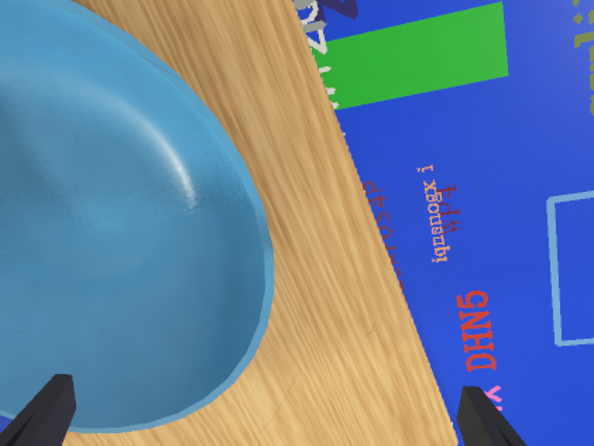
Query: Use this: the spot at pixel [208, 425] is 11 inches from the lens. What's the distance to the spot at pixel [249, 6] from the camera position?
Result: The depth is 7.1 inches.
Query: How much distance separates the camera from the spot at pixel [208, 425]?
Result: 11 inches, going by the figure you gave.
